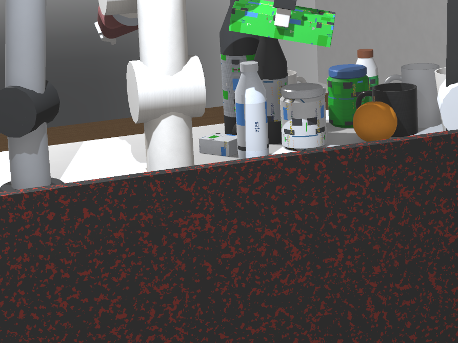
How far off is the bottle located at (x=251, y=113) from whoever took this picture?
234 cm.

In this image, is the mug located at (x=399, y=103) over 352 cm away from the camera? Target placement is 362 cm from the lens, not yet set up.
No.

